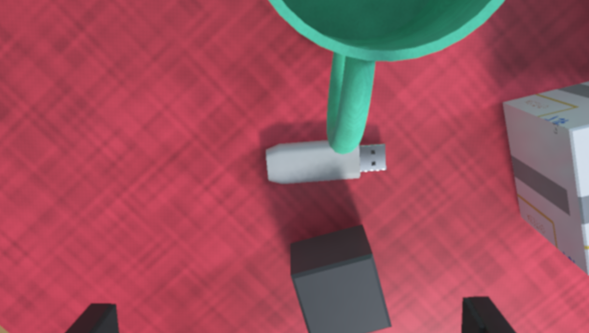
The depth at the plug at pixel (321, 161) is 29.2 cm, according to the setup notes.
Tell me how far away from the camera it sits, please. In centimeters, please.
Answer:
29.2 cm
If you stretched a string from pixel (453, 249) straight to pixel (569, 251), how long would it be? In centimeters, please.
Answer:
7.4 cm
